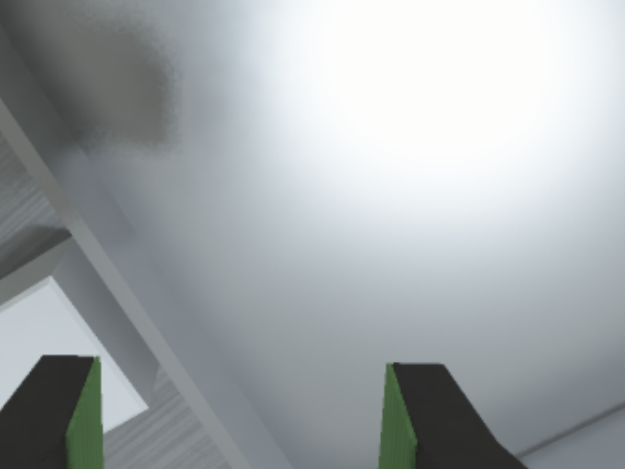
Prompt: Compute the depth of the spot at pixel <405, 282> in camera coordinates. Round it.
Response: about 26 centimetres

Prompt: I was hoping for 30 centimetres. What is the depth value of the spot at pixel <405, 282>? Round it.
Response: about 26 centimetres

